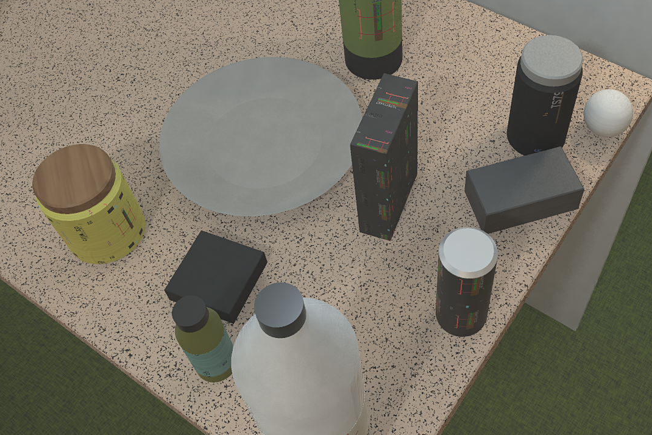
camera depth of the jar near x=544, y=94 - 81.2 centimeters
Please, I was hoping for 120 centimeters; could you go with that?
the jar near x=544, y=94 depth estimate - 81.2 centimeters
